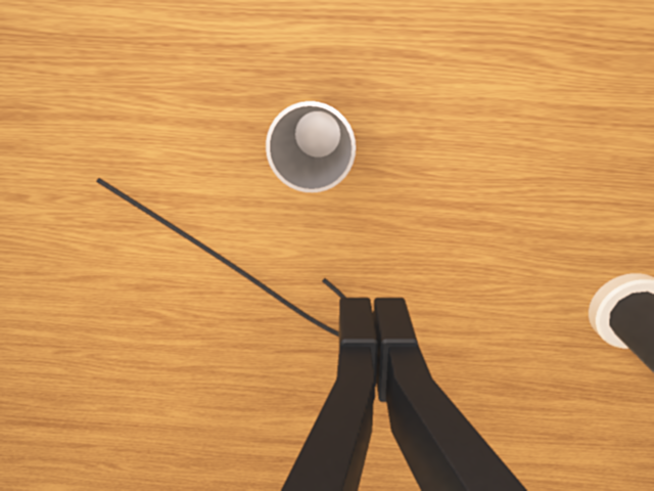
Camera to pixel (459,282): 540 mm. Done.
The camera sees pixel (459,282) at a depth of 540 mm.
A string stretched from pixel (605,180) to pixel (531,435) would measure 348 mm.
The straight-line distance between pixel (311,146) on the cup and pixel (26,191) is 334 mm.
